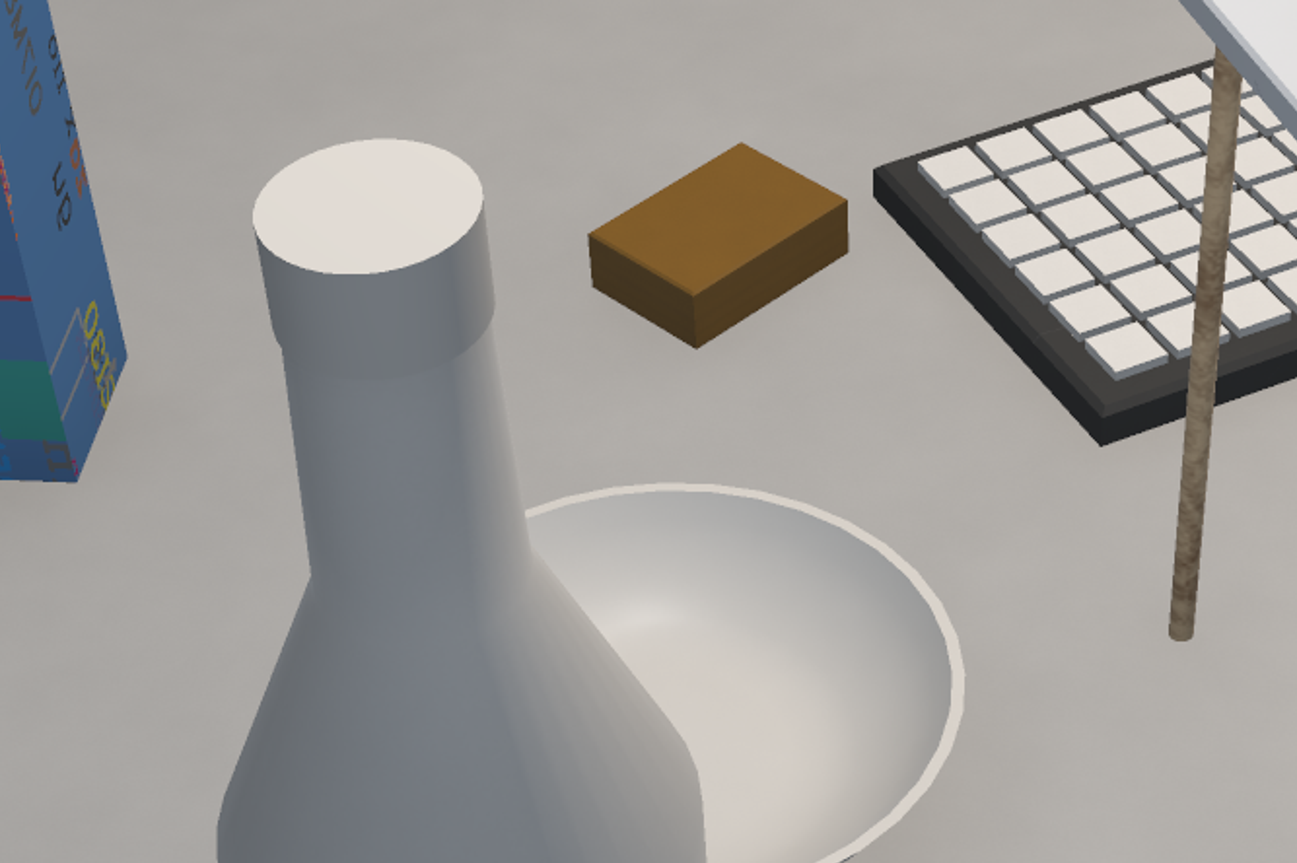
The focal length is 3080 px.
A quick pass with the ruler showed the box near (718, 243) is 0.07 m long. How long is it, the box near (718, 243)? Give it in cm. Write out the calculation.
Real span ≈ 7.0 cm (given)
So the length is 7.0 cm.
